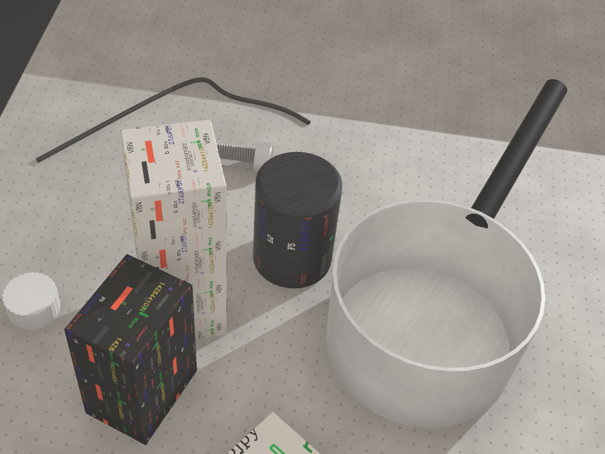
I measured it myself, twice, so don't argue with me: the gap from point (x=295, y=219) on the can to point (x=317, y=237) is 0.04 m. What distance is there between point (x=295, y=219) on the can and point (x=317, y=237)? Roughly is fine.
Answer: 0.04 m
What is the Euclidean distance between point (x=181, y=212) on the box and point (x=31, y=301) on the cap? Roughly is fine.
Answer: 0.23 m
